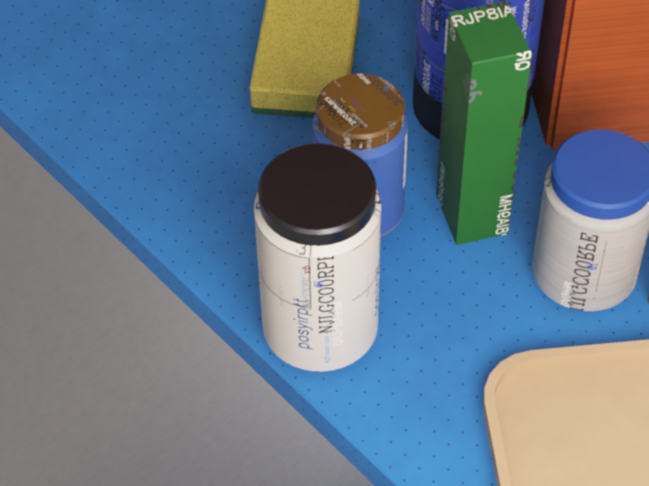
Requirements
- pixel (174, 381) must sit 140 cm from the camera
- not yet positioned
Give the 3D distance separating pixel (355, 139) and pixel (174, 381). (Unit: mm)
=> about 1158 millimetres
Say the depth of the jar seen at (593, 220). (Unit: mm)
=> about 1010 millimetres
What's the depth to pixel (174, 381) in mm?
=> about 2145 millimetres
